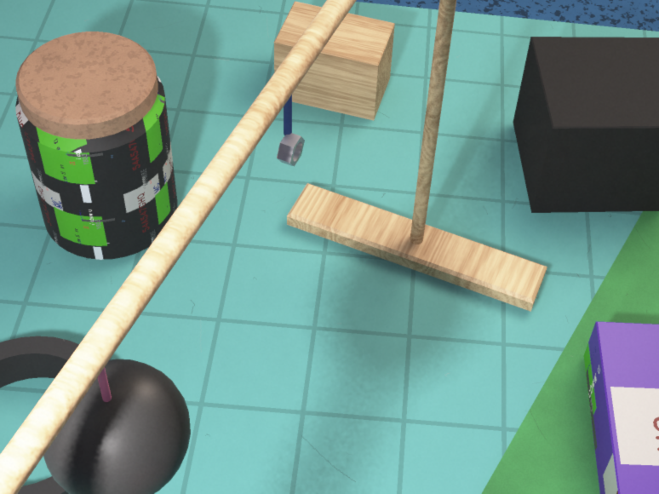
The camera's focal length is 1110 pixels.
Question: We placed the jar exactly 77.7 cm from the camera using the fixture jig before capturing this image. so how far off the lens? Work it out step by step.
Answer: Depth ≈ 77.7 cm, as given
Answer: 77.7 cm
